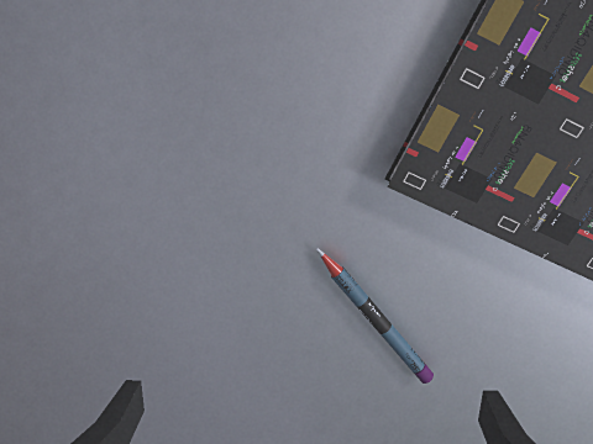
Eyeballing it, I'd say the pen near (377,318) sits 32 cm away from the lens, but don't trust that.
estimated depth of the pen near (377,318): 28 cm
